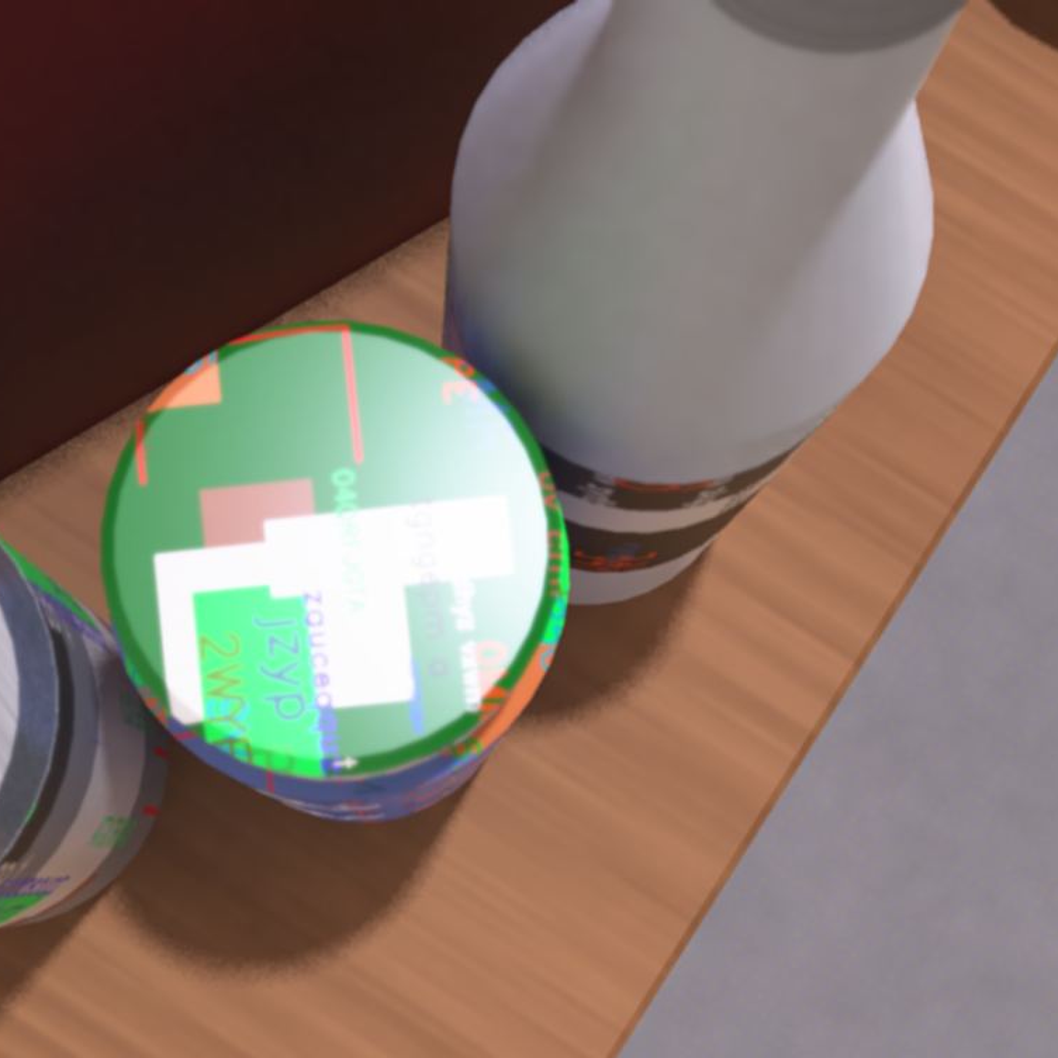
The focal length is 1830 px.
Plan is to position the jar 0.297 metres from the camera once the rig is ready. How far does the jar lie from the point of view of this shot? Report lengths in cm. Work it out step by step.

True span ~ 6.0 cm
Endpoints: (126, 446), (542, 675)
Span in pixels = sqrt((542 - 126)**2 + (675 - 446)**2) = 475 px
Distance = focal length * true span / span in pixels = 1830 * 6.0 / 475 = 23.1 cm
